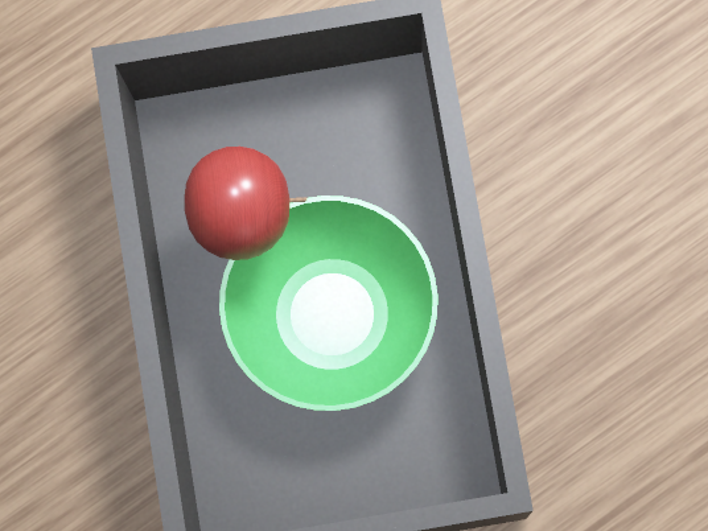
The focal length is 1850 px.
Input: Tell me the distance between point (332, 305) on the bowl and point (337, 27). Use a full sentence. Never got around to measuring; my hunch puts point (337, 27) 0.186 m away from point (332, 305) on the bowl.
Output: The direct distance between point (332, 305) on the bowl and point (337, 27) works out to 0.163 m.
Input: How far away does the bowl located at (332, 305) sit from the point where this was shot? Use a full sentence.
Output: The bowl located at (332, 305) has a depth from the camera of 1.093 m.
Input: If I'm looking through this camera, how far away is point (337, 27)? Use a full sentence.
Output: The camera is separated from point (337, 27) by 1.055 m.
